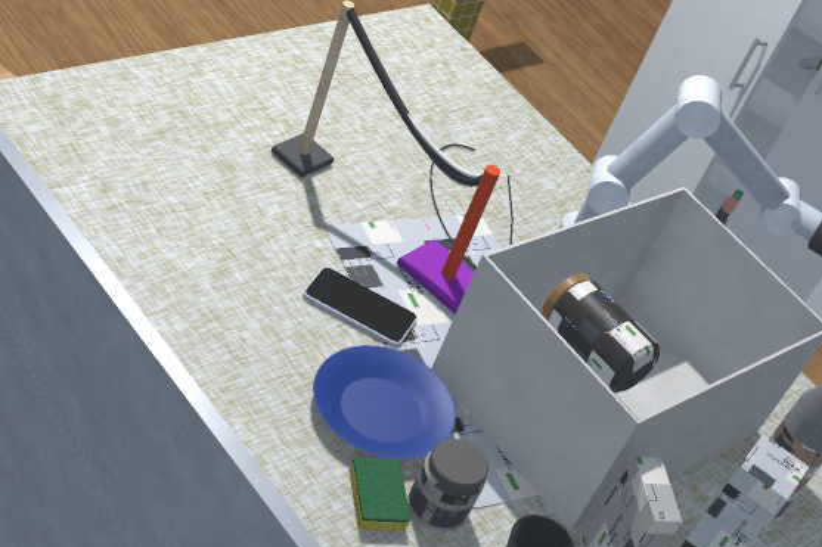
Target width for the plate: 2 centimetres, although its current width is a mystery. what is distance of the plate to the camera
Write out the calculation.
Real span ≈ 19.0 cm
Edges: (318, 369), (449, 434)
Span in the image = √((449 - 318)² + (434 - 369)²) = 146 px
Focal length ≈ 1390 px
Distance from the camera = focal length × real span / span in the image = 1390 × 19.0 / 146 = 180.9 cm
